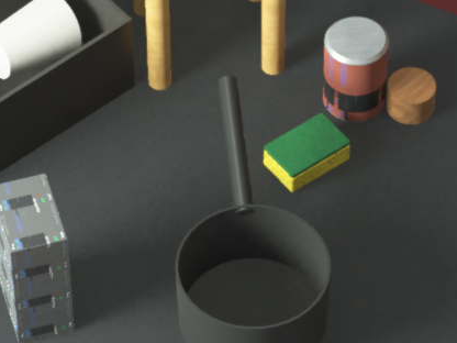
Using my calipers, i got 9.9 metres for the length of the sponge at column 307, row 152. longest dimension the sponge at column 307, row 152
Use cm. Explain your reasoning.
9.9 metres can't be right, so I'll go by the picture.
Depth: about 358.7 cm
Edges: (273, 172), (340, 132)
Span in pixels = sqrt((340 - 273)^2 + (172 - 132)^2) = 78 px
Focal length: about 3110 px
Actual span = depth * span in pixels / focal length = 358.7 * 78 / 3110 = 9.0 cm
